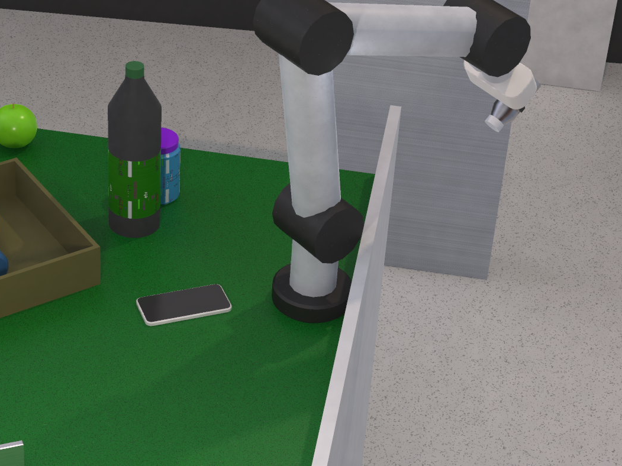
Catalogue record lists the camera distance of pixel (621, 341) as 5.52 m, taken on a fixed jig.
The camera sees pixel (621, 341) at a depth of 5.52 m.
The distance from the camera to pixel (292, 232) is 3.61 m.
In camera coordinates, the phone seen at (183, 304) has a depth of 3.7 m.
